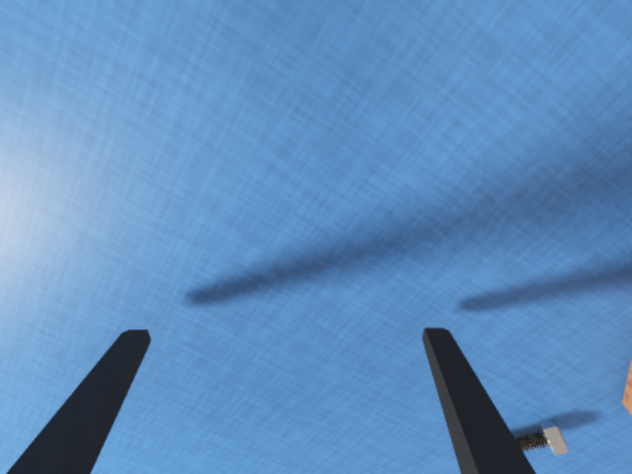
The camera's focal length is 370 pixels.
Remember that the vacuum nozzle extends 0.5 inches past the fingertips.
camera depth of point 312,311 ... 4.4 inches
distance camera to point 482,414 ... 3.1 inches
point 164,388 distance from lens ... 5.2 inches
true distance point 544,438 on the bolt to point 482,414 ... 2.9 inches
